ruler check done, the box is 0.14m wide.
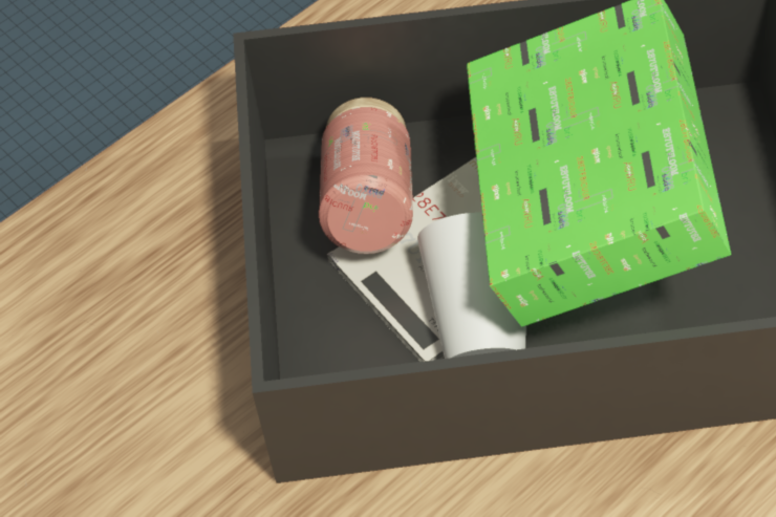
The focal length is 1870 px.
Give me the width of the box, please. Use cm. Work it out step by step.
True size = 14.0 cm, as given
No estimate is needed, so the answer is 14.0 cm.
